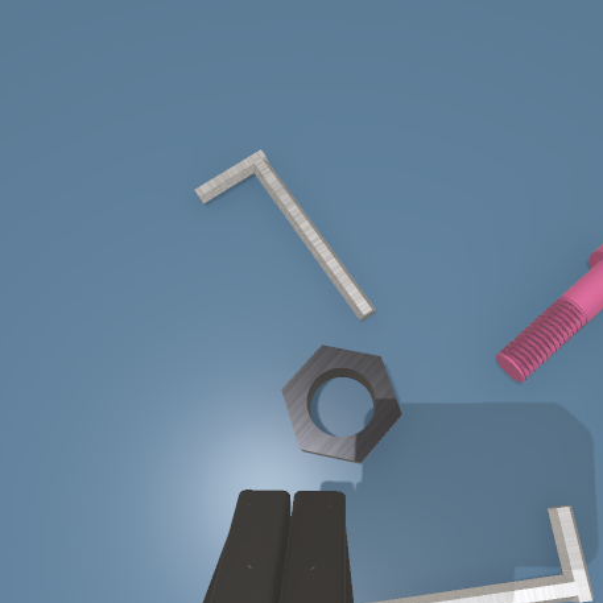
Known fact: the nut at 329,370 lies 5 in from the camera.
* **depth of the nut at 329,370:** 5 in
